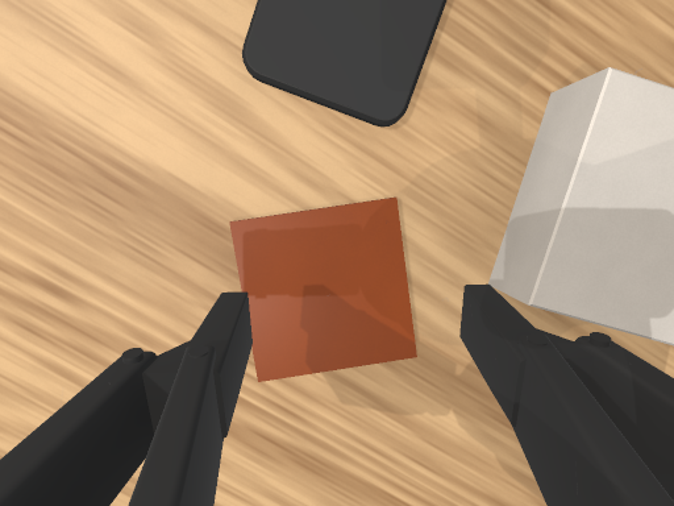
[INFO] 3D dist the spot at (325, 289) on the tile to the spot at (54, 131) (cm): 13
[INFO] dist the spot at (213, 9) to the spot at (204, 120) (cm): 4.4
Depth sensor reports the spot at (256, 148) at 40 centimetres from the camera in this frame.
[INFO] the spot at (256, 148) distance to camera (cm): 40
